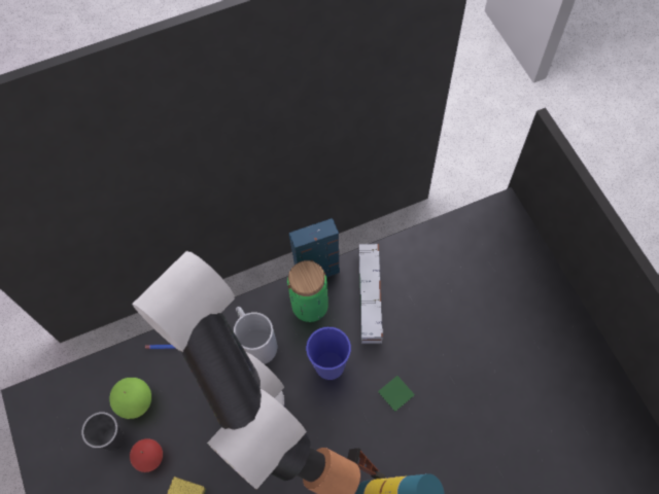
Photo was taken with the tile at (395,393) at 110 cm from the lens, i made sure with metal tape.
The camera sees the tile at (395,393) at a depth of 110 cm.
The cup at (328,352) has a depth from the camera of 112.9 cm.
